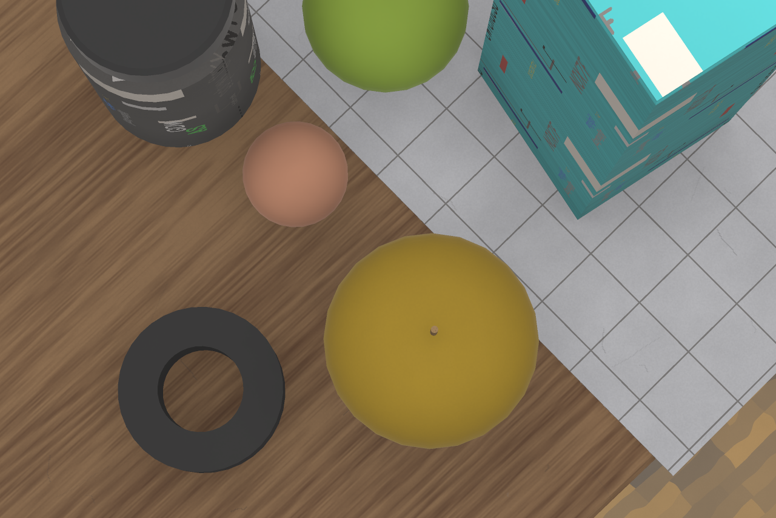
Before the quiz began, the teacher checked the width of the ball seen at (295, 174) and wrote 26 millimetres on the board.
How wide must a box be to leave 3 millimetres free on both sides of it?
32 millimetres.

